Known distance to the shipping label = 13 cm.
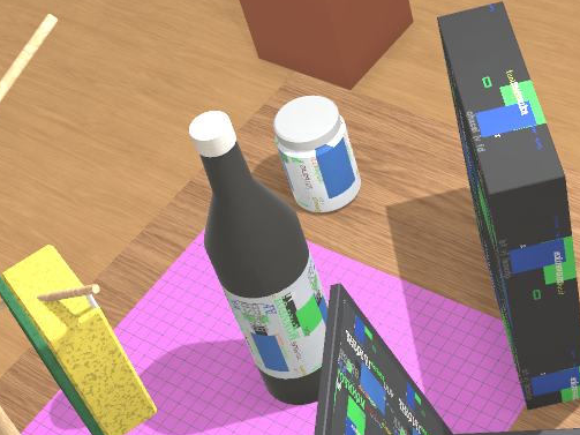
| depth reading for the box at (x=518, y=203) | 85.6 cm |
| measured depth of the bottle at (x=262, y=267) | 96.2 cm |
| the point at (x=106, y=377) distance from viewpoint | 74.5 cm |
